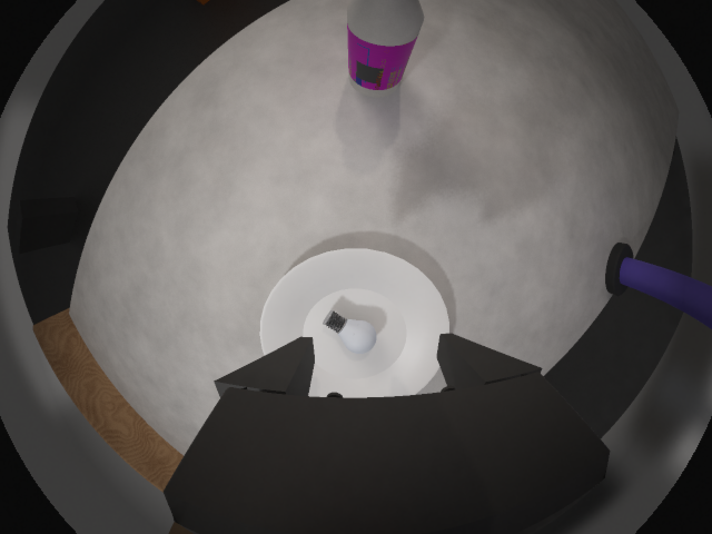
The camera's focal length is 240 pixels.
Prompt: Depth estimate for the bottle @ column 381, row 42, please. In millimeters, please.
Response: Close to 110 millimetres.

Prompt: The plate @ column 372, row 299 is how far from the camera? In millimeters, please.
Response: Its depth is about 233 millimetres.

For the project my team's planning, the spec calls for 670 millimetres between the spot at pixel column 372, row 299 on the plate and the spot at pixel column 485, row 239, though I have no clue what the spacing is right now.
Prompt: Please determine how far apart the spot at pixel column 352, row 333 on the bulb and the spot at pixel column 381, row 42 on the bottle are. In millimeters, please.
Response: Roughly 232 millimetres.

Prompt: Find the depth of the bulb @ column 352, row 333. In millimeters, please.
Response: About 210 millimetres.

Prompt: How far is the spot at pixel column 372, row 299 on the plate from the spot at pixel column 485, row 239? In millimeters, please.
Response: Somewhere around 135 millimetres.

